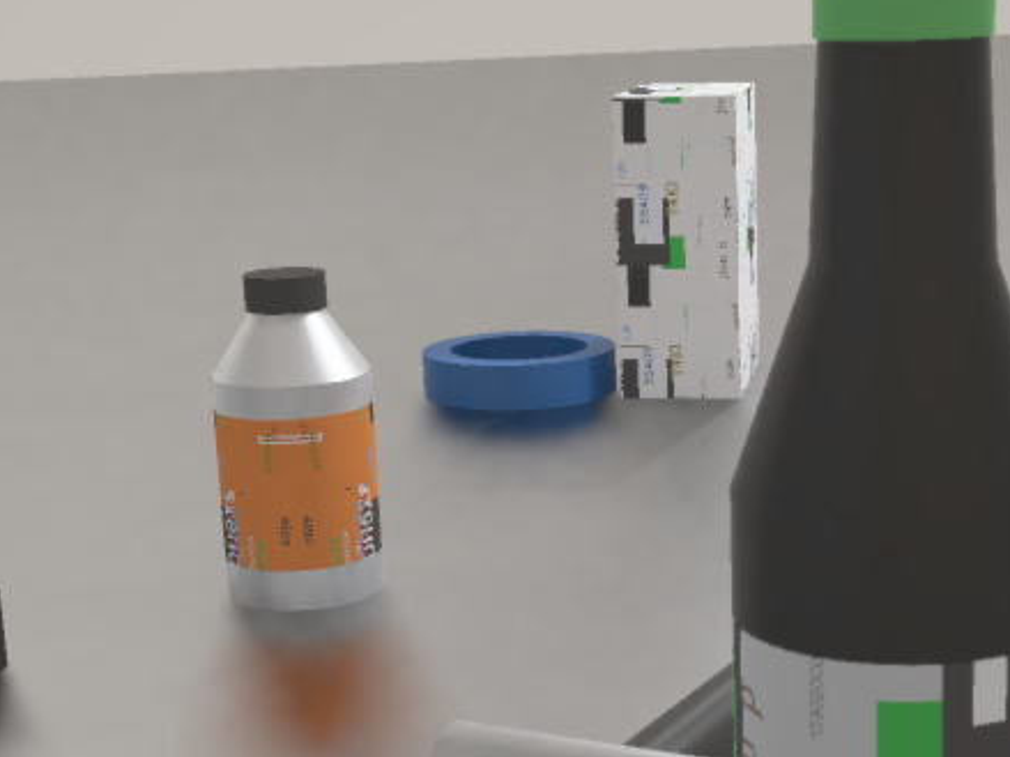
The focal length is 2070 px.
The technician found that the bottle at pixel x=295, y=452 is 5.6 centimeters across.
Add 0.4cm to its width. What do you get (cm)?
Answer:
6cm.
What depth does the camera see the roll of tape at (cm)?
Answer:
About 108.2cm.
